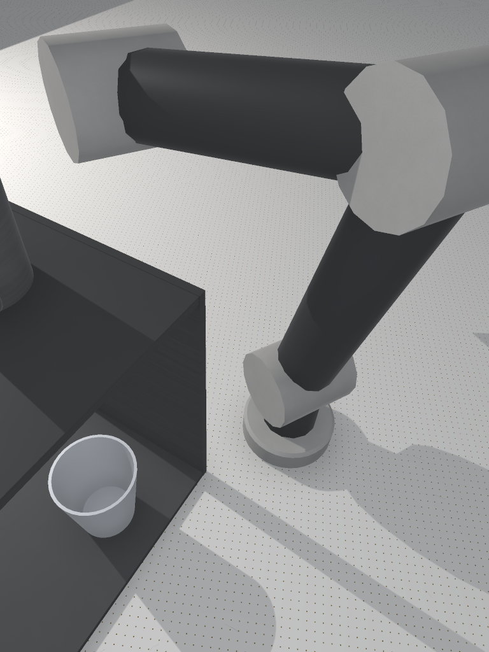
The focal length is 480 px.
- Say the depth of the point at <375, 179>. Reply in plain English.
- I'd say 27.3 cm.
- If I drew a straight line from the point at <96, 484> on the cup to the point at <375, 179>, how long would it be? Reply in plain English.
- Around 46 cm, point to point.
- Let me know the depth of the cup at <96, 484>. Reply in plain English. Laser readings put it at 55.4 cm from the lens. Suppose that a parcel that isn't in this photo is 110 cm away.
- Depth: 55.4 cm.
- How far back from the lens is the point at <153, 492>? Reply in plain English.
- 56.7 cm from the camera.
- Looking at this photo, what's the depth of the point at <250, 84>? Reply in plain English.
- 29.8 cm.
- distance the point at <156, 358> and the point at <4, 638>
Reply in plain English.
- I get 30.7 cm.
